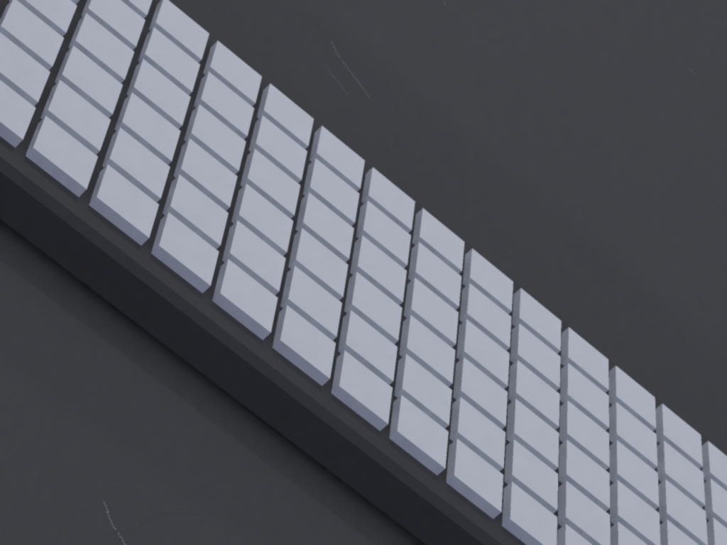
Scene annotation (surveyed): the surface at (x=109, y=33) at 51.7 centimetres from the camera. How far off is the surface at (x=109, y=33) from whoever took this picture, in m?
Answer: 0.517
